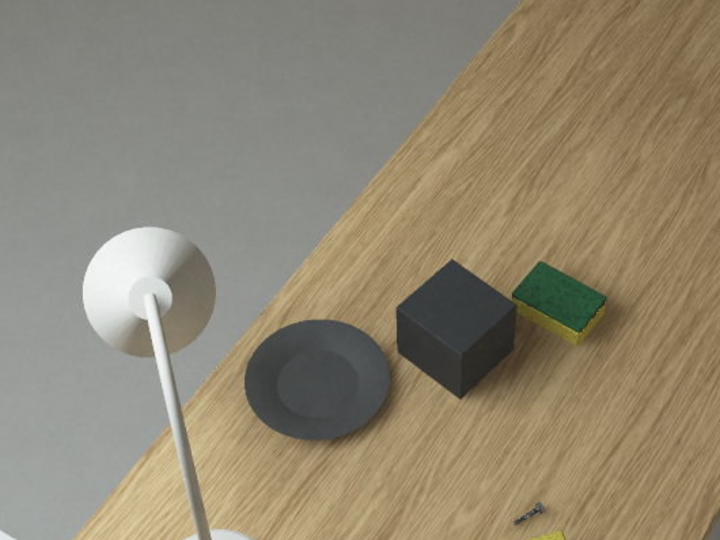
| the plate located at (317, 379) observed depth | 163 cm |
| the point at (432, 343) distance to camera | 158 cm |
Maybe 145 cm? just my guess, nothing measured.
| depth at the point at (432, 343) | 158 cm |
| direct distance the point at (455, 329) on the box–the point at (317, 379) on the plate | 17 cm |
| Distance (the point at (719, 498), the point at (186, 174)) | 167 cm |
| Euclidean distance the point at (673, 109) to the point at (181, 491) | 78 cm |
